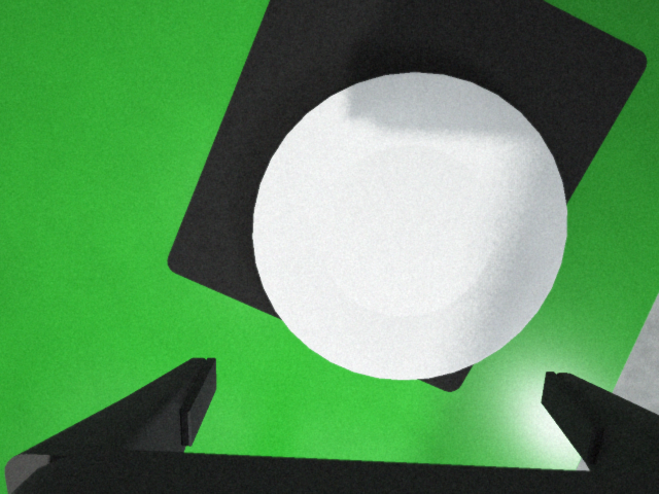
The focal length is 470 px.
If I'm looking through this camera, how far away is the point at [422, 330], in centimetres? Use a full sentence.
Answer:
The range from the camera to the point at [422, 330] is 43.1 centimeters.
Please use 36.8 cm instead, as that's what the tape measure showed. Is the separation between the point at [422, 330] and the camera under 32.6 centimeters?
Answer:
no
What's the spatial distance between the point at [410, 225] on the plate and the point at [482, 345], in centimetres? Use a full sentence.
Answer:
Measured point to point, the point at [410, 225] on the plate and the point at [482, 345] are 10.7 centimeters apart.
